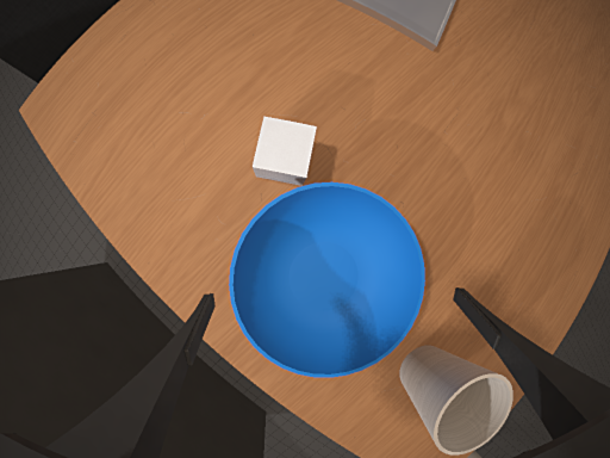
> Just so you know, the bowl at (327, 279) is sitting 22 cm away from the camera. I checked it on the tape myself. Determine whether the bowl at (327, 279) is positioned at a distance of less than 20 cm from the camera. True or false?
False
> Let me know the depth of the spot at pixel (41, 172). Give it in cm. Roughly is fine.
71 cm
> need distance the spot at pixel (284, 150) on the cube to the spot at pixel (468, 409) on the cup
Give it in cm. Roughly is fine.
22 cm
